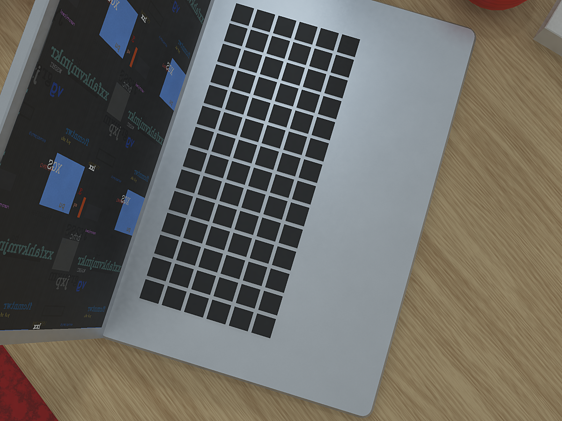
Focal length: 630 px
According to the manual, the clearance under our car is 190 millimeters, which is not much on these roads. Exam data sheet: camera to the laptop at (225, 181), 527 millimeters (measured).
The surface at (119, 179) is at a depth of 464 millimeters.
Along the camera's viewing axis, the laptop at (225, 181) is 527 millimeters out.
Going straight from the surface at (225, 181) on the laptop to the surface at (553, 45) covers 306 millimeters.
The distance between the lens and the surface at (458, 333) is 525 millimeters.
